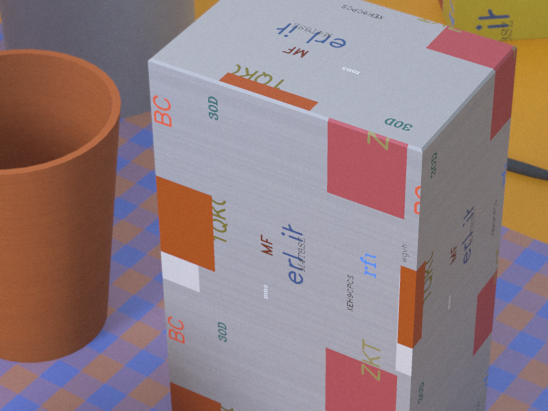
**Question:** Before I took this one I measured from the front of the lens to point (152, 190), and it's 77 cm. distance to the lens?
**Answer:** 77 cm

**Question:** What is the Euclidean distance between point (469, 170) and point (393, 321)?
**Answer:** Roughly 5.4 cm

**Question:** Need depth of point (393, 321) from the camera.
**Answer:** Roughly 55.9 cm

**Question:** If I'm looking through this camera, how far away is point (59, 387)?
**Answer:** Roughly 67.2 cm

